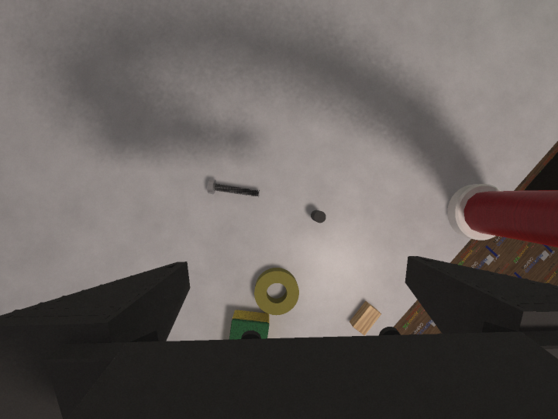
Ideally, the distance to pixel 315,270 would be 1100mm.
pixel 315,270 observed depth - 402mm
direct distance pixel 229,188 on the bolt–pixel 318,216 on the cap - 141mm
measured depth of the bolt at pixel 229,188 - 373mm
